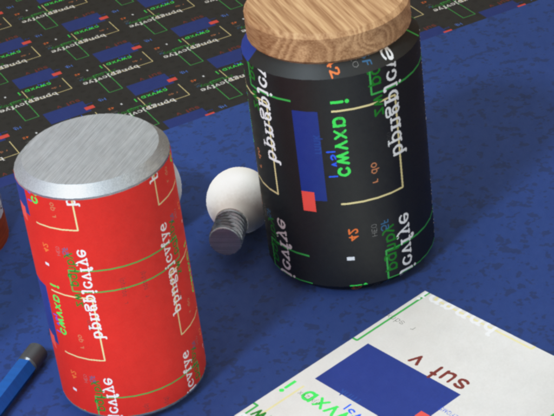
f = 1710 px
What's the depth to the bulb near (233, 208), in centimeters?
Close to 84.3 centimetres.
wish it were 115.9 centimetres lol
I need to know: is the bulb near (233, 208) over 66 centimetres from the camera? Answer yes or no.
Yes.
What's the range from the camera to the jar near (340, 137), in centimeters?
Roughly 76.6 centimetres.
